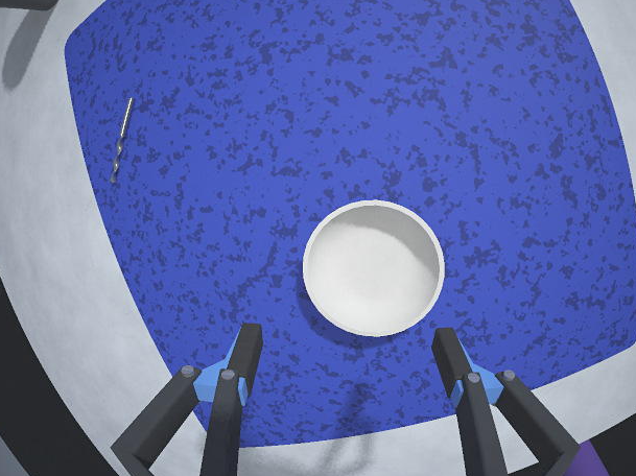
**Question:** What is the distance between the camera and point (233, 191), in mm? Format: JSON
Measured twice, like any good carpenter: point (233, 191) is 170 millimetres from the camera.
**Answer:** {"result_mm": 170}

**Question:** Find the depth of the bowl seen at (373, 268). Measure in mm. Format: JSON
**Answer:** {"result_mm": 159}

